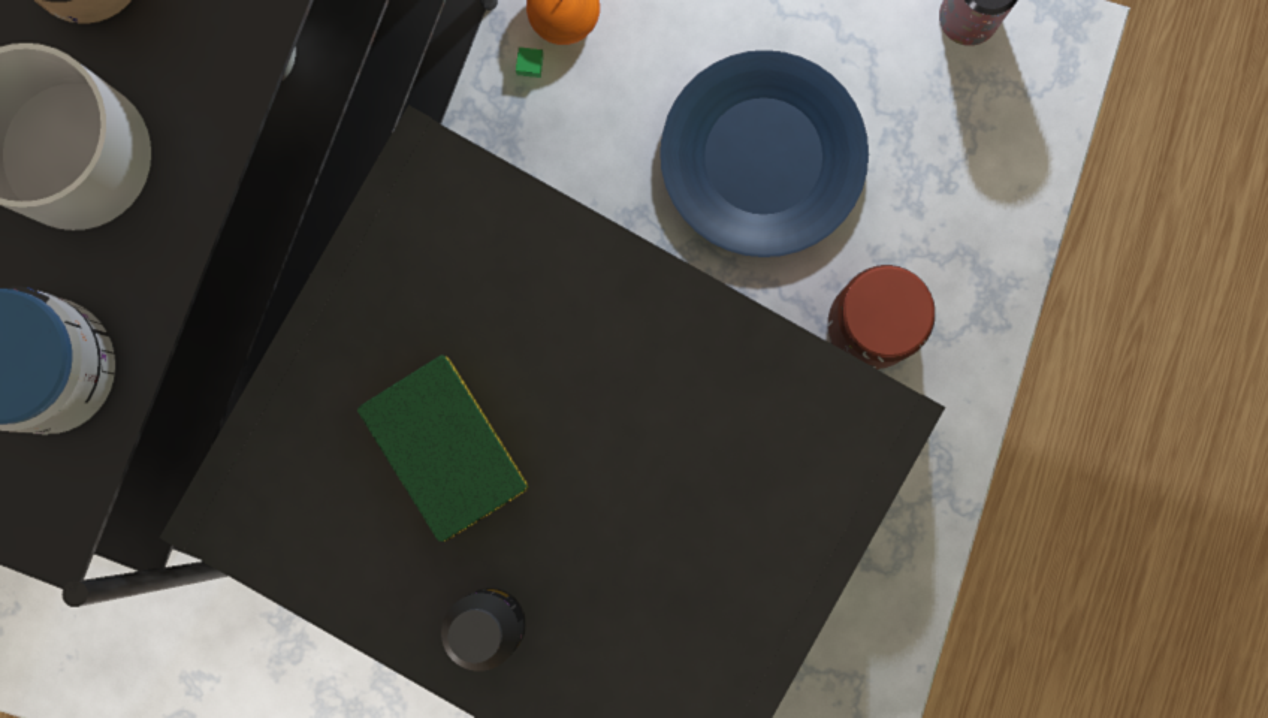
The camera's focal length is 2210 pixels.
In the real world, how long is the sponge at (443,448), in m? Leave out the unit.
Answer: 0.1
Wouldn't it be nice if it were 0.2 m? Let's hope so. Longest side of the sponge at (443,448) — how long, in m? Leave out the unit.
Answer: 0.1
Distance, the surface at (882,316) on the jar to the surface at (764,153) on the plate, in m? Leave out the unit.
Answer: 0.22
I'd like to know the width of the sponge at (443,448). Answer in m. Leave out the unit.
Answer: 0.06
